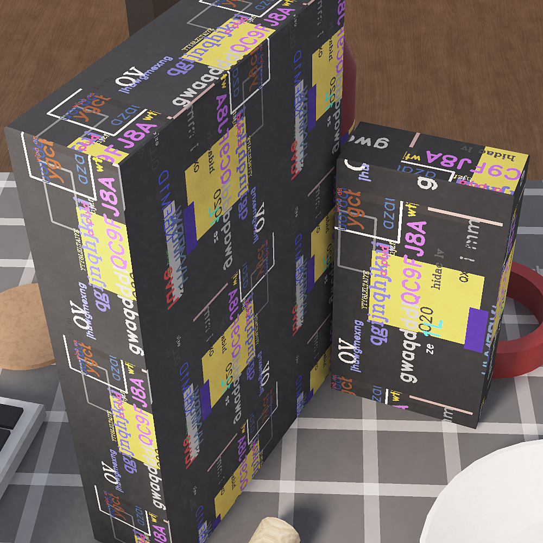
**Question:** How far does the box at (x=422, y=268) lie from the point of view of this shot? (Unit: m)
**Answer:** 0.595

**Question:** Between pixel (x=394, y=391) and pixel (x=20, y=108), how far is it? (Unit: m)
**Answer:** 1.932

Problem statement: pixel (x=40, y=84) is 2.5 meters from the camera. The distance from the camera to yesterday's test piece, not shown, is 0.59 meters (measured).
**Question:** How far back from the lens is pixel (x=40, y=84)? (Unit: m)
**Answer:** 2.5

